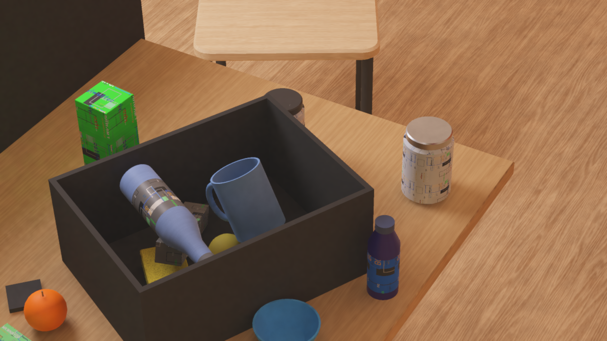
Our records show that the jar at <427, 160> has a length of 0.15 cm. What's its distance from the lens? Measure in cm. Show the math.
0.15 cm can't be right, so I'll go by the picture.
True span ≈ 14.8 cm
Endpoints: (425, 204), (429, 116)
Span in pixels = √((429 − 425)² + (204 − 116)²) = 88 px
Focal length ≈ 1320 px
Distance from the camera = focal length × true span / span in pixels = 1320 × 14.8 / 88 = 222.0 cm
